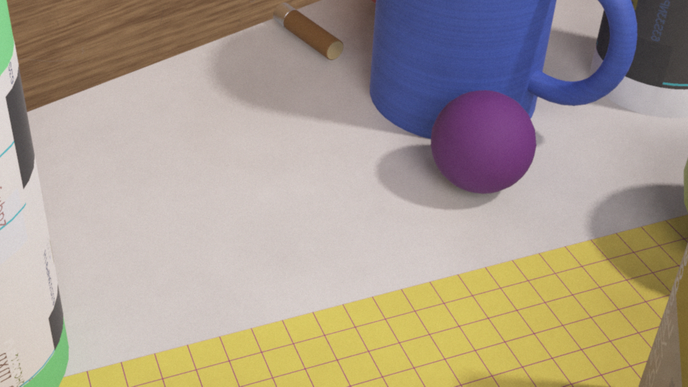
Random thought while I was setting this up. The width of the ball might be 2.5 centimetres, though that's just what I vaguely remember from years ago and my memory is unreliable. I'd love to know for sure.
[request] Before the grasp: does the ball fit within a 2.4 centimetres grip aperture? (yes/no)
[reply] no
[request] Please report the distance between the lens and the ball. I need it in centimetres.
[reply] 35.6
